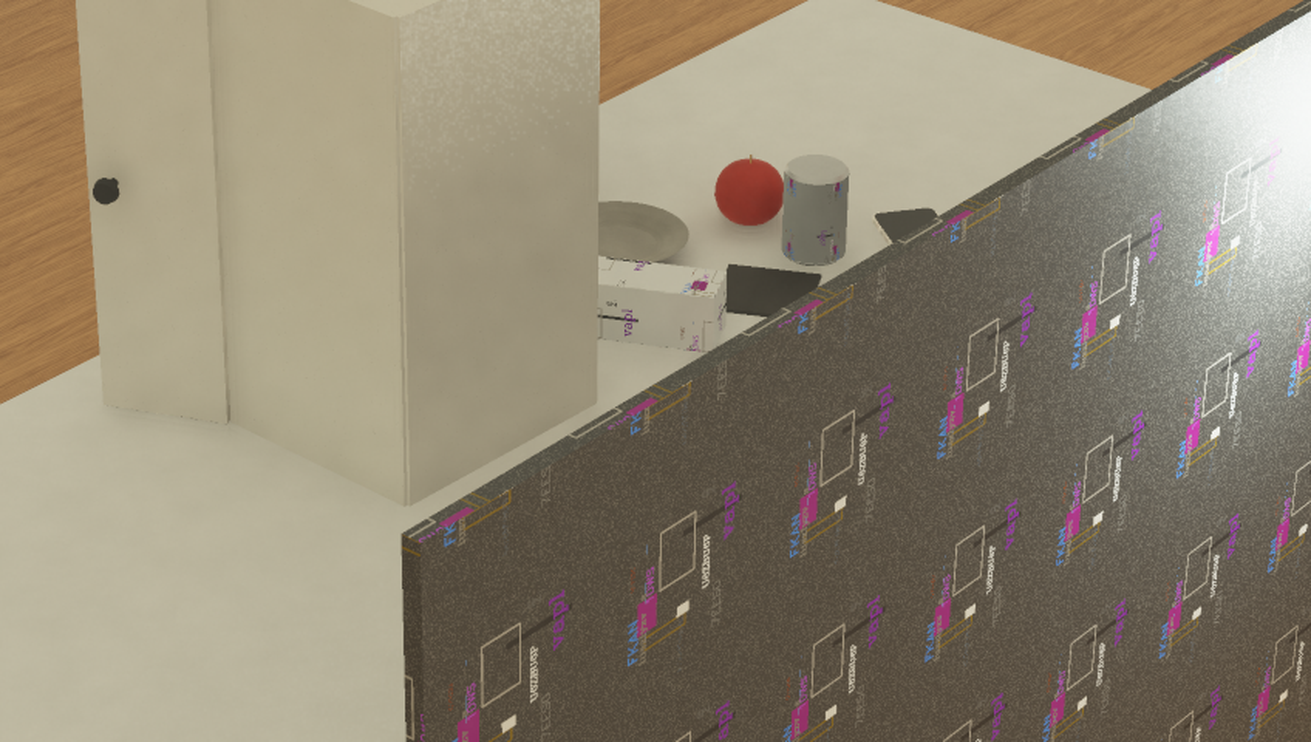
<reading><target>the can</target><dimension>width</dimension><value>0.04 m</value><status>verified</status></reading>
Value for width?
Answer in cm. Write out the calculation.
Physical size = 4.0 cm (as stated)
So the width is 4.0 cm.
